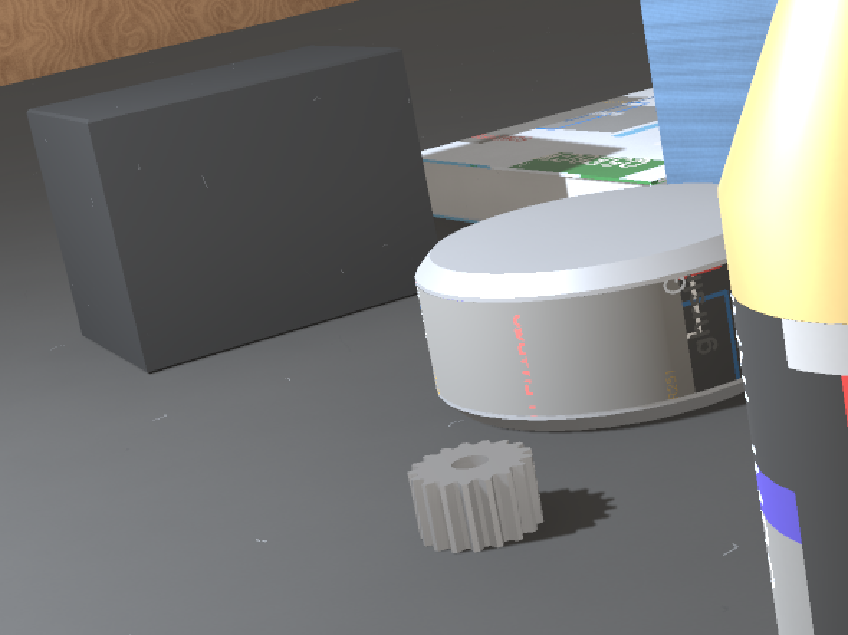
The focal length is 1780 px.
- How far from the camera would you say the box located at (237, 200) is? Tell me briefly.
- Depth: 0.488 m.
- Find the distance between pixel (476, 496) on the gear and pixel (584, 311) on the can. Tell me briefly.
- Estimated: 0.06 m.
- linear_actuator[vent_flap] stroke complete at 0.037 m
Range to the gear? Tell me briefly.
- Looks like 0.32 m.
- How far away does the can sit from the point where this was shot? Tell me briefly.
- The depth is 0.363 m.
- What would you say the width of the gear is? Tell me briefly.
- That'd be about 0.022 m.
